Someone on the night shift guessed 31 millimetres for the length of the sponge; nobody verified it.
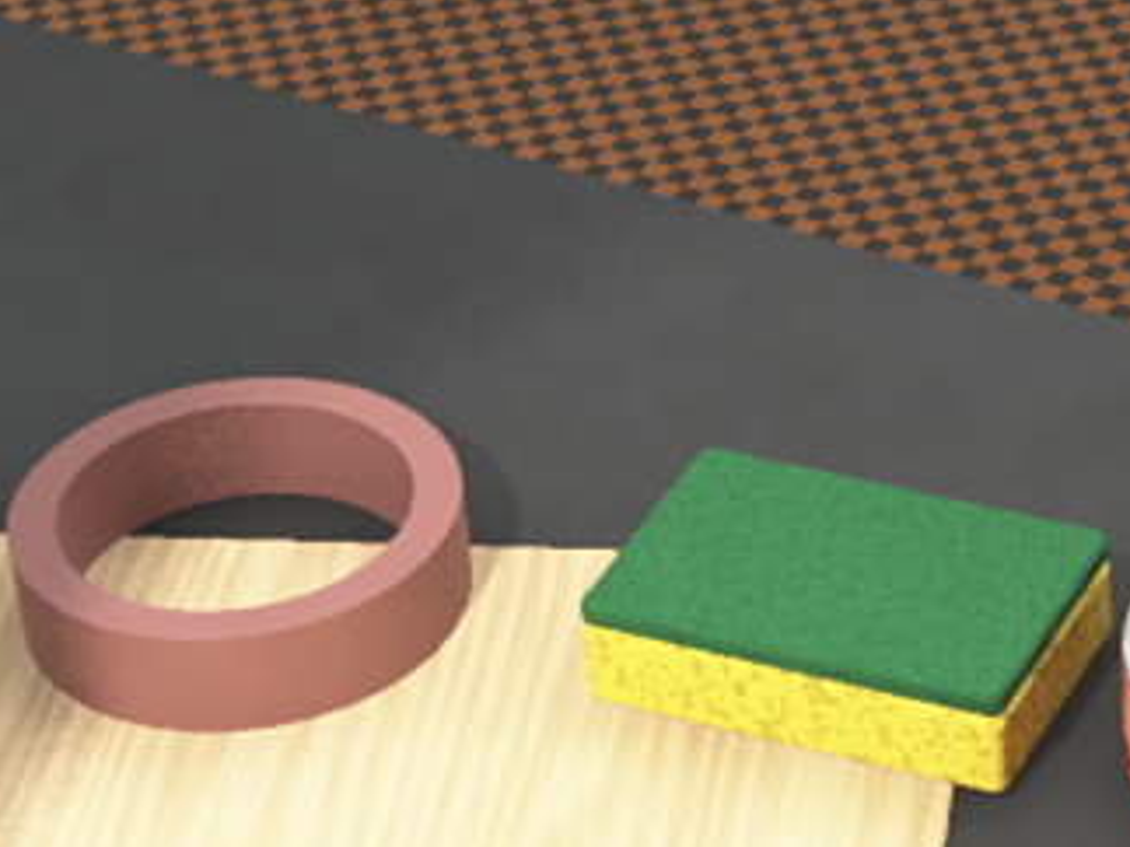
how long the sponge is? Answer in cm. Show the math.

Distance ≈ 102.7 cm
Opposite edges: (616, 560), (1083, 670)
Apparent size = √((1083 − 616)² + (670 − 560)²) = 480 px
Focal length ≈ 4980 px
True size = distance × apparent size ÷ focal length = 102.7 × 480 ÷ 4980 = 9.9 cm
